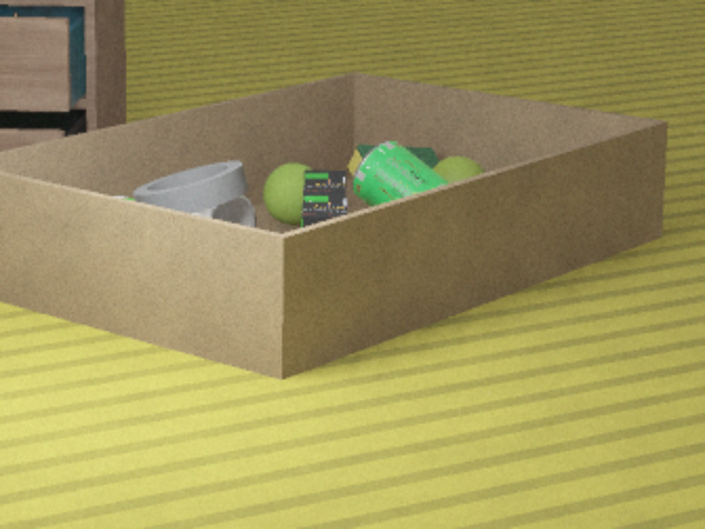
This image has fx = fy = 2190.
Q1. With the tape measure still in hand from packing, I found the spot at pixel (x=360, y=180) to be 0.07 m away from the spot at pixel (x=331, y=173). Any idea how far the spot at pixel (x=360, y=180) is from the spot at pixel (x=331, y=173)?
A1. It comes to 0.07 m.

